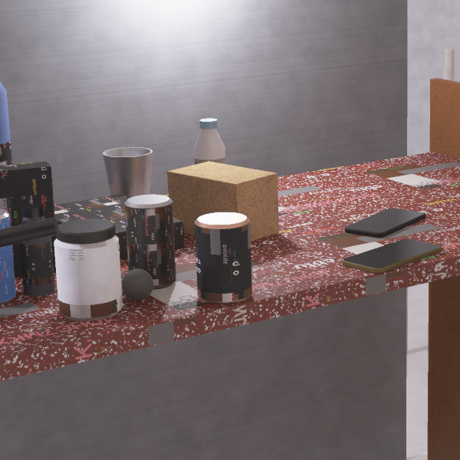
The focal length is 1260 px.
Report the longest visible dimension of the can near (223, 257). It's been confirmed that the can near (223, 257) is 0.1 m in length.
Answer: 0.1 m
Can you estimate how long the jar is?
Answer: 0.11 m
